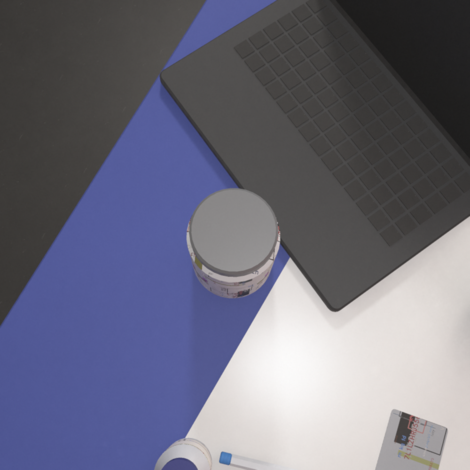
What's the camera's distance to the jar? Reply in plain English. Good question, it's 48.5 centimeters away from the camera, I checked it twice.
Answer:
That's given as 48.5 centimeters.
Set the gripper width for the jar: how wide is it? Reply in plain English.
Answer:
7.6 centimeters wide.
